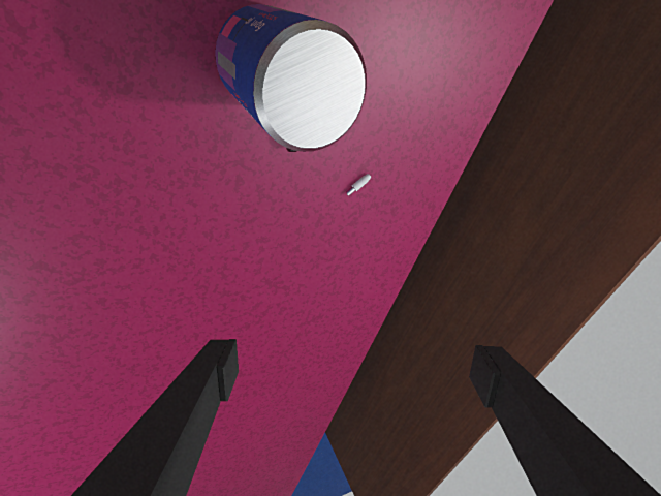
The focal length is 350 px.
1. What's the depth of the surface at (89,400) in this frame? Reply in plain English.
The distance from the camera to the surface at (89,400) is 41.4cm.
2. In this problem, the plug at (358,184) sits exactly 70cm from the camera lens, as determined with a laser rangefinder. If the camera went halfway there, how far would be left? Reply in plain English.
Going by the figure you gave, it's 35cm.
